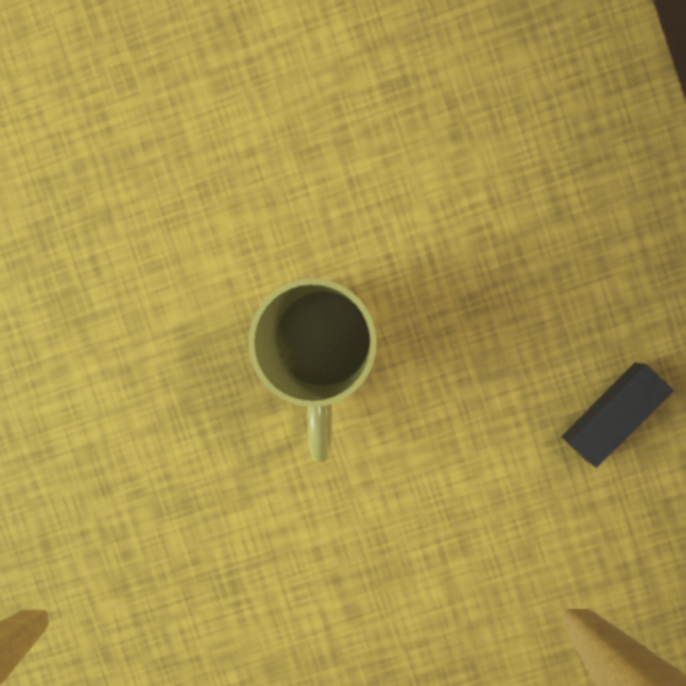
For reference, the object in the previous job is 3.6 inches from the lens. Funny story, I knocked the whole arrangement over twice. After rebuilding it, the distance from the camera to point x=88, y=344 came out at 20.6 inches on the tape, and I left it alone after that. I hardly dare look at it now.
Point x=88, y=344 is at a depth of 20.6 inches.
